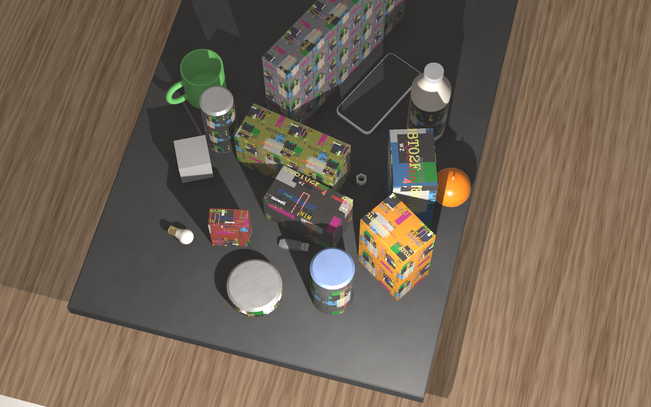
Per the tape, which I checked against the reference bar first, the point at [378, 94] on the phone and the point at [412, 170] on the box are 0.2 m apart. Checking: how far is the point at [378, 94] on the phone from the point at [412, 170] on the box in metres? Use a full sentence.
Going straight from the point at [378, 94] on the phone to the point at [412, 170] on the box covers 0.2 m.
